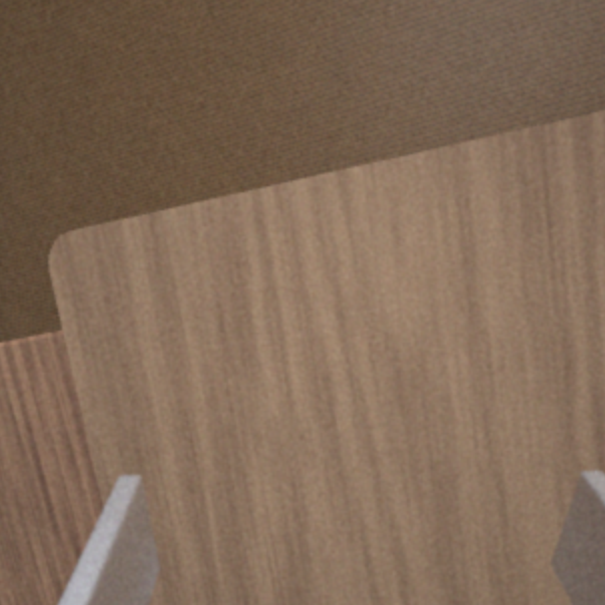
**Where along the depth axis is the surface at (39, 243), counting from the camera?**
approx. 42.4 in

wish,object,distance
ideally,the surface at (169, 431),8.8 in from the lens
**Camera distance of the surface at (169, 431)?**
approx. 8.1 in

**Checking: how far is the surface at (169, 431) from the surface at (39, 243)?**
approx. 40.4 in

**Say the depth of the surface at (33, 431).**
approx. 8.8 in

